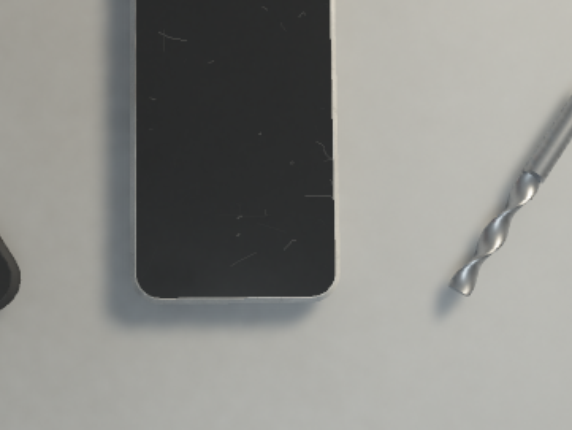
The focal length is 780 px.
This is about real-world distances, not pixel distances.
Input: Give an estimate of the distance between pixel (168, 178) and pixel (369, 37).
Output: 8.7 cm
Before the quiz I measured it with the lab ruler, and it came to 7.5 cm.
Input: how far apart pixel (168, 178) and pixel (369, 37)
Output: 7.5 cm
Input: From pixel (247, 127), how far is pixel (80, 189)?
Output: 5.1 cm
